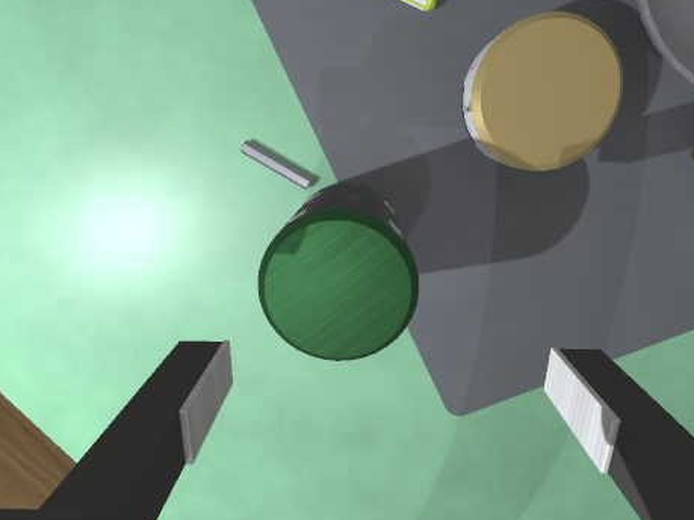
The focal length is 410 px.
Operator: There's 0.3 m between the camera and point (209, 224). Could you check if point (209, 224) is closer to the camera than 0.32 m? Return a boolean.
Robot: True
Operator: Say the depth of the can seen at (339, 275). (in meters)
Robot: 0.19 m
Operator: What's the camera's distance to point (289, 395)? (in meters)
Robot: 0.34 m
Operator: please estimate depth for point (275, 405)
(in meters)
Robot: 0.34 m
